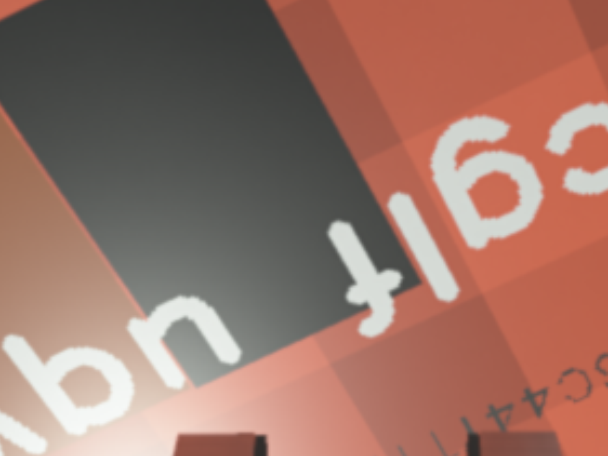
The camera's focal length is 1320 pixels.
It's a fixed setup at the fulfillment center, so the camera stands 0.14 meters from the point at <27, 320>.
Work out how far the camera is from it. 0.14 meters
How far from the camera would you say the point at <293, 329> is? 0.143 meters
